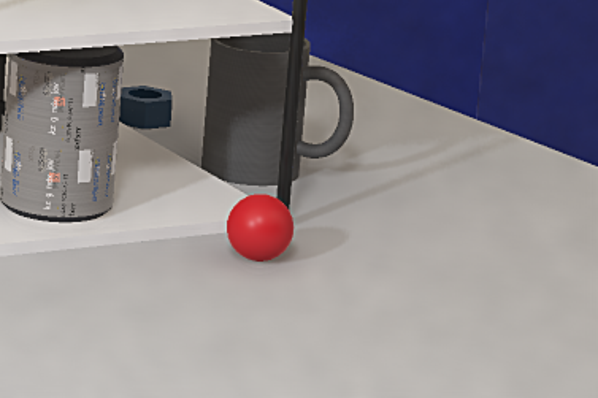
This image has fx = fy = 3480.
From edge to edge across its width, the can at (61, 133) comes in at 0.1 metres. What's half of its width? 0.05 metres
